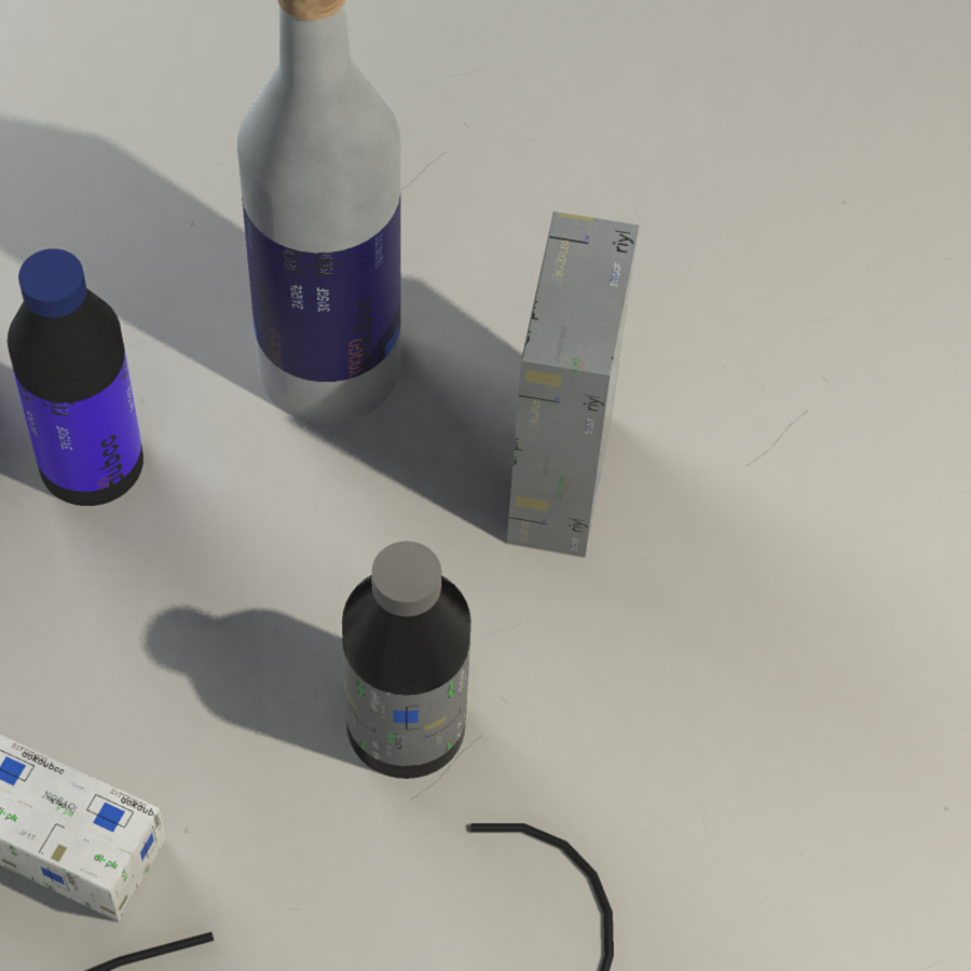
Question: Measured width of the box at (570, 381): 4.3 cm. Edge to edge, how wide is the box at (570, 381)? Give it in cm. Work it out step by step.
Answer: Actual span = 4.3 cm (given)
There's nothing to calculate: the width is 4.3 cm.
